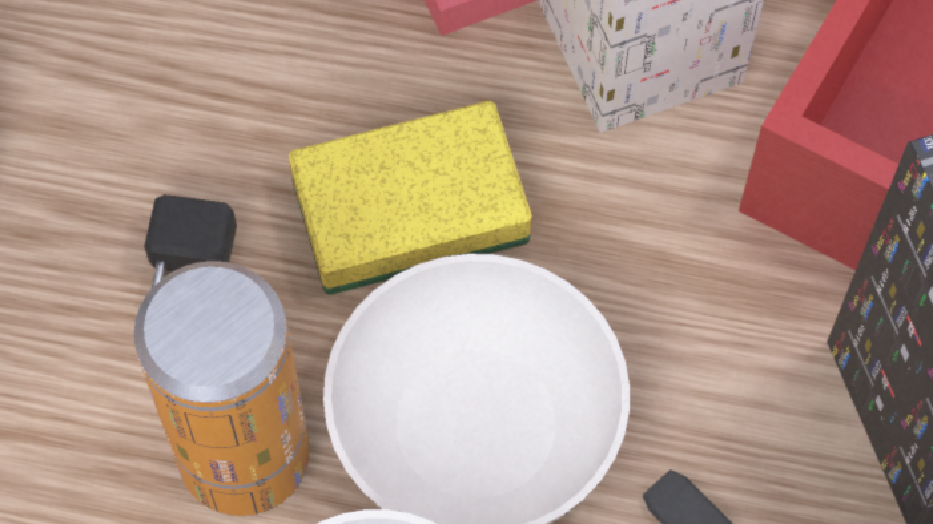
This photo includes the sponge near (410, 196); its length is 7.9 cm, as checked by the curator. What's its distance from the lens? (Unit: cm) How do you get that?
Physical size: about 7.9 cm (your figure)
Edge pixels: (305, 224), (515, 170)
Apparent size = sqrt((515 - 305)^2 + (224 - 170)^2) = 217 px
Focal length: about 2170 px
Distance = focal length * physical size / apparent size = 2170 * 7.9 / 217 = 79.0 cm
